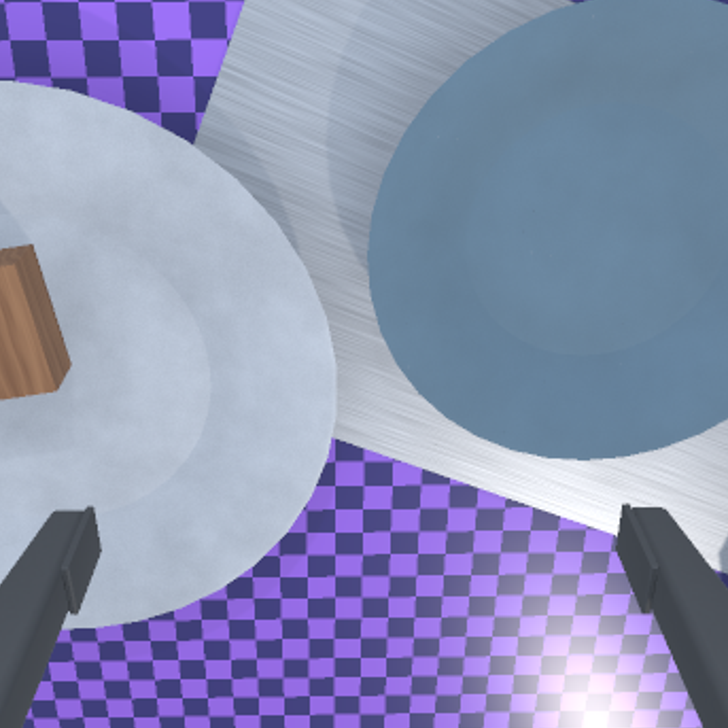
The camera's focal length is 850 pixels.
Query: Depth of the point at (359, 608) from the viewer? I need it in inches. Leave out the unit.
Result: 17.7
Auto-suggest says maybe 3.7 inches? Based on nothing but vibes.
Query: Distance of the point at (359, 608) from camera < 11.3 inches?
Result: no
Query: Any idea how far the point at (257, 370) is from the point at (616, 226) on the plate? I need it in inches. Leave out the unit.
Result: 6.4
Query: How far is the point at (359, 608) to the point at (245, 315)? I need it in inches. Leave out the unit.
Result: 7.1
